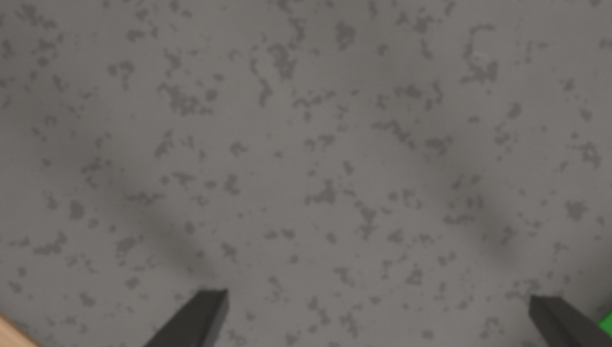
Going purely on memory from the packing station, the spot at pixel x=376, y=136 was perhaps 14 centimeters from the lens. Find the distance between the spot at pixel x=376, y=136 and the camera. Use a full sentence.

The spot at pixel x=376, y=136 is at a depth of 12.4 centimeters.

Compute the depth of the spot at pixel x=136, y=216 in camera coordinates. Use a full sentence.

The range from the camera to the spot at pixel x=136, y=216 is 13.2 centimeters.

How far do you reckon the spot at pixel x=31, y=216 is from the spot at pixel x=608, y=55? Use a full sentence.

A string stretched from the spot at pixel x=31, y=216 to the spot at pixel x=608, y=55 would measure 14.4 centimeters.

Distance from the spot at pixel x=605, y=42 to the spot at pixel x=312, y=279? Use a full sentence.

Measured in 3D, the distance from the spot at pixel x=312, y=279 to the spot at pixel x=605, y=42 is 9.1 centimeters.

